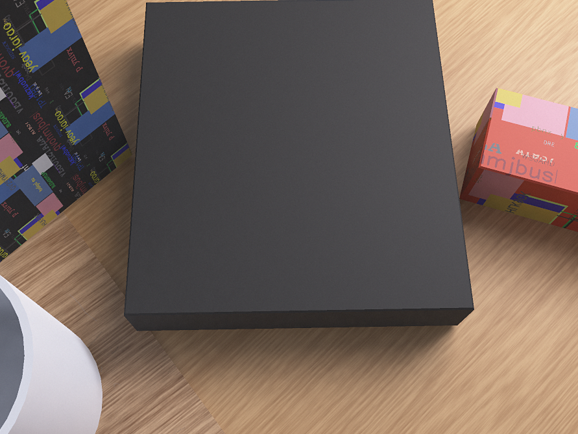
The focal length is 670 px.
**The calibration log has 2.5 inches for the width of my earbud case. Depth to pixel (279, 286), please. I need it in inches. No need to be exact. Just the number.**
12

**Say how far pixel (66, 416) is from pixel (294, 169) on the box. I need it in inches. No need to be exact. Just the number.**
6

